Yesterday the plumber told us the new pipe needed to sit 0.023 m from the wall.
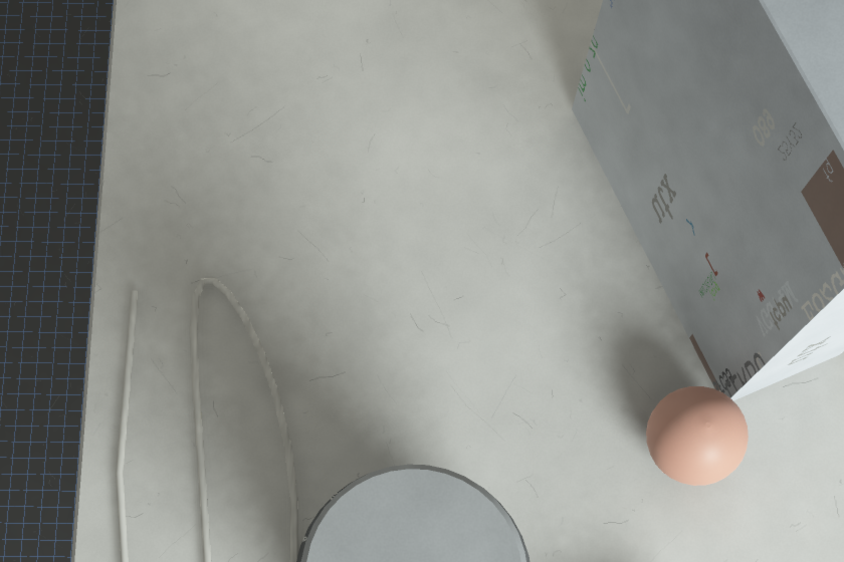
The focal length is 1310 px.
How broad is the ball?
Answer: Somewhere near 0.042 m.
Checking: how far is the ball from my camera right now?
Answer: Roughly 0.544 m from the viewpoint.
